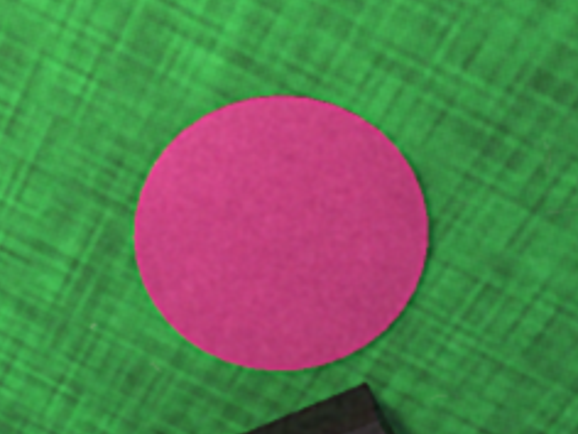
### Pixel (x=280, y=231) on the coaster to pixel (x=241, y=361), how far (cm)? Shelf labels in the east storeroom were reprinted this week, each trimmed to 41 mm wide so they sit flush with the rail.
Looks like 4.5cm.

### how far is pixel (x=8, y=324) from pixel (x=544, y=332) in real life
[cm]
I'd say 16.6cm.

